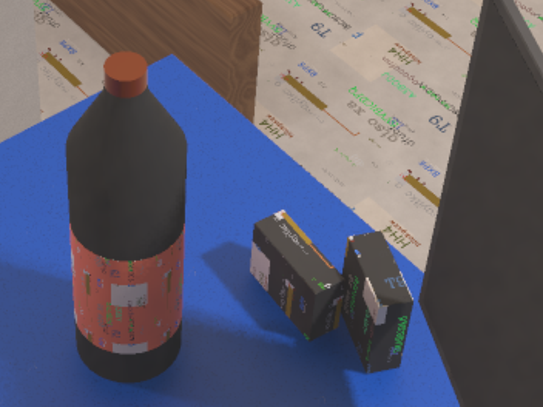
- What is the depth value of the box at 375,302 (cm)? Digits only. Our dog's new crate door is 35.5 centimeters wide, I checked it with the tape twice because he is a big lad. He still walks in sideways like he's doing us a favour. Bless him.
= 117.3
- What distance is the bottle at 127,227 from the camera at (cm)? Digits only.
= 106.8
